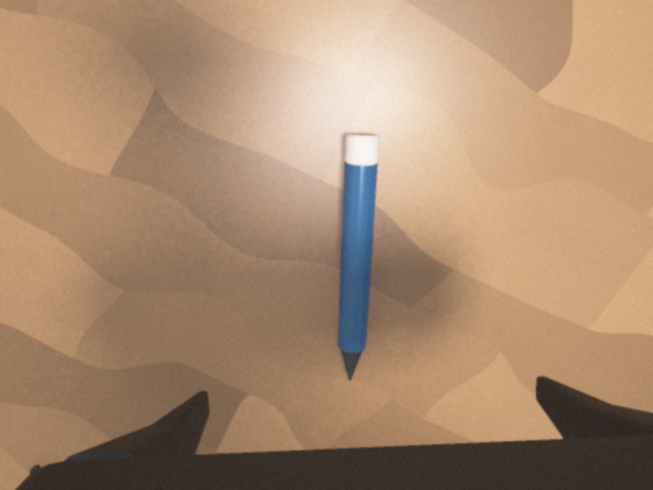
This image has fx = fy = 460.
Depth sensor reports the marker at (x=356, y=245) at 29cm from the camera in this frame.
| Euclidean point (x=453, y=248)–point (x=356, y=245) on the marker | 7cm |
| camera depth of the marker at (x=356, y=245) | 29cm |
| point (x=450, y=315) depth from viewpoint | 33cm |
